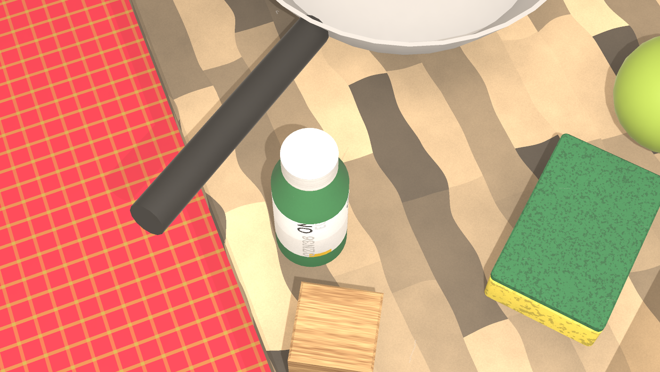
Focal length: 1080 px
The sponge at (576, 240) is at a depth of 604 millimetres.
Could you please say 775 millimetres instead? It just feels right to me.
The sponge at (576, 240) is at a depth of 604 millimetres.
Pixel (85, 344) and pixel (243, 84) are 862 millimetres apart.
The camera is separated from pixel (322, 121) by 675 millimetres.
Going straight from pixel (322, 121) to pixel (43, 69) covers 1011 millimetres.
